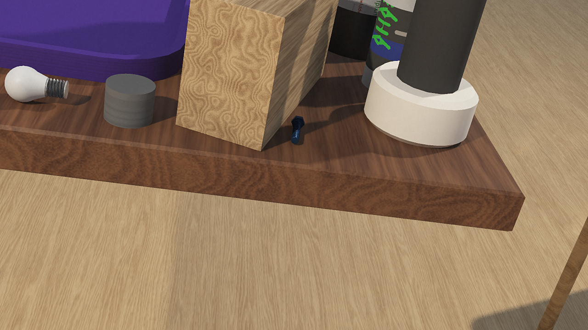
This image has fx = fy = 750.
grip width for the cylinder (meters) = 0.029
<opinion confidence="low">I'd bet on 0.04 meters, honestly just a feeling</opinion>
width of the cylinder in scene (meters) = 0.029
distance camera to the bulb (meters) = 0.447
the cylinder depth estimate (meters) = 0.444
